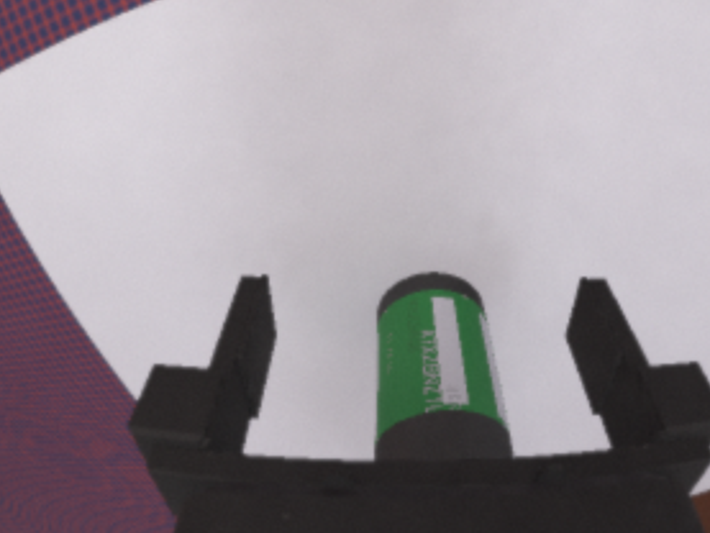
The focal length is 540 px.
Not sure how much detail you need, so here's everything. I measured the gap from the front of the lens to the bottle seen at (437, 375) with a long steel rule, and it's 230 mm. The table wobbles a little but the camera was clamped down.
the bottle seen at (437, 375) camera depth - 230 mm
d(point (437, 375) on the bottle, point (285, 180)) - 118 mm
